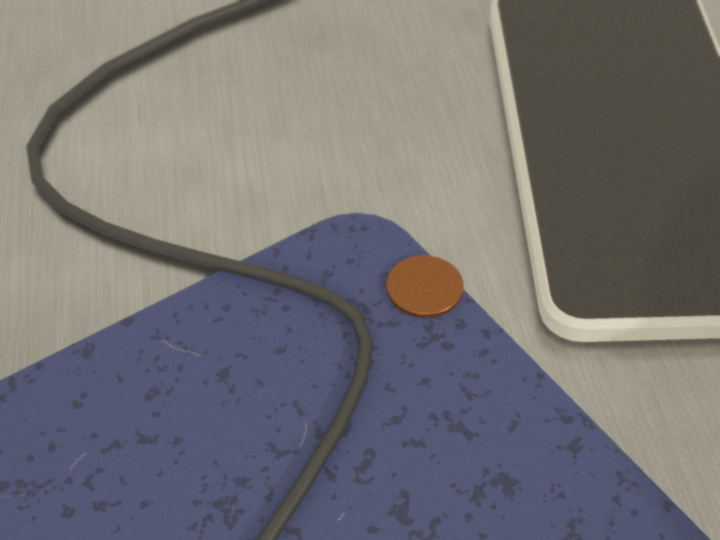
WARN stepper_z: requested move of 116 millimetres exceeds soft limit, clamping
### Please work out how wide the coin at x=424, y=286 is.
20 millimetres.

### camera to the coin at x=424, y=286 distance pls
270 millimetres.

